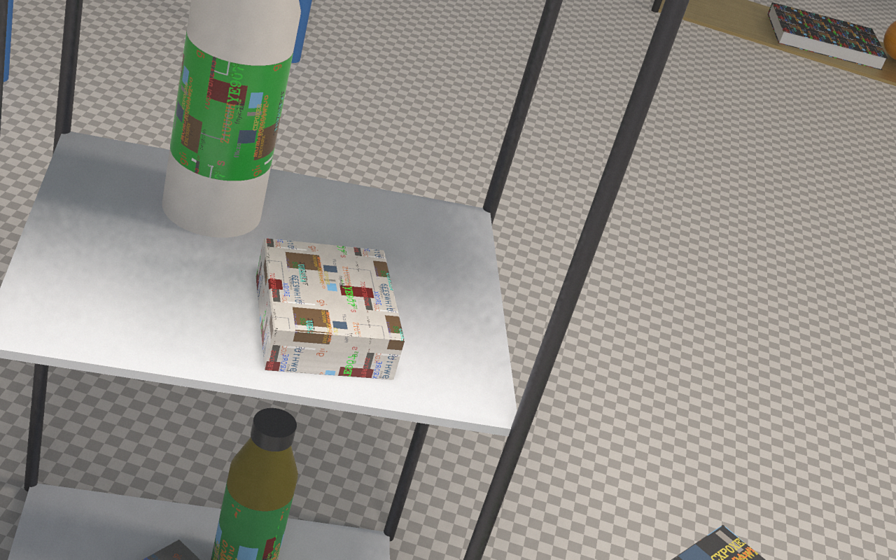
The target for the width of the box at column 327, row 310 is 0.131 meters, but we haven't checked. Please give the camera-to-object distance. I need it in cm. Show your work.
Physical size ≈ 7.6 cm
Edge pixels: (258, 303), (397, 314)
Size in pixels = √((397 − 258)² + (314 − 303)²) = 139 px
Focal length ≈ 1320 px
Depth = focal length × physical size ÷ size in pixels = 1320 × 7.6 ÷ 139 = 72.2 cm
